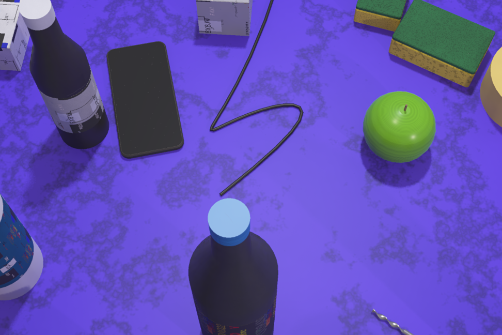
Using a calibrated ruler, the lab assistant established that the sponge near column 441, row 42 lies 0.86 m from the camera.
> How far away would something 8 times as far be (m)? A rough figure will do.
6.88
